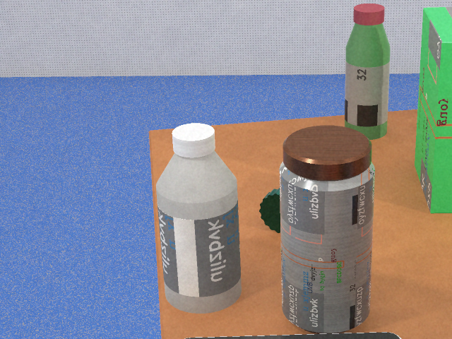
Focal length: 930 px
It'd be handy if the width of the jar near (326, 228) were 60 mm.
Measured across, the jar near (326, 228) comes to 63 mm.
